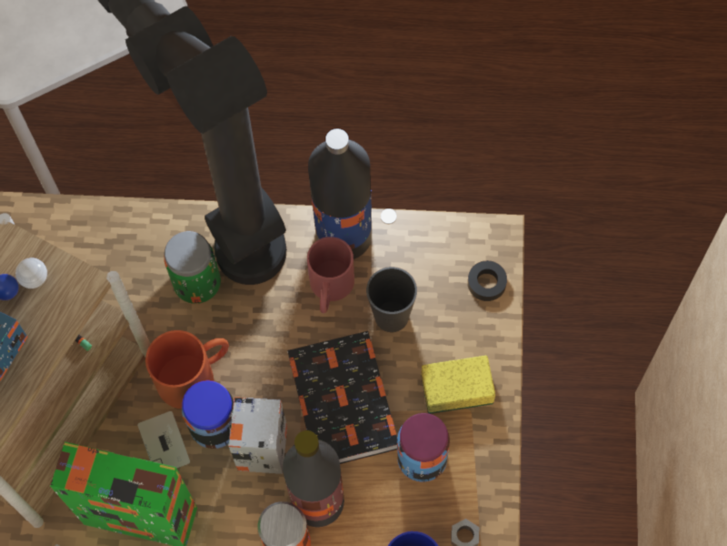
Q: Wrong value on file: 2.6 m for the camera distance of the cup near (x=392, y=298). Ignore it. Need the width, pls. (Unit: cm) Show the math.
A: Depth ≈ 208.1 cm
Opposite edges: (368, 299), (414, 299)
Apparent span = 414 − 368 = 46 px
Focal length ≈ 1400 px
Real span = depth × apparent span ÷ focal length = 208.1 × 46 ÷ 1400 = 6.8 cm
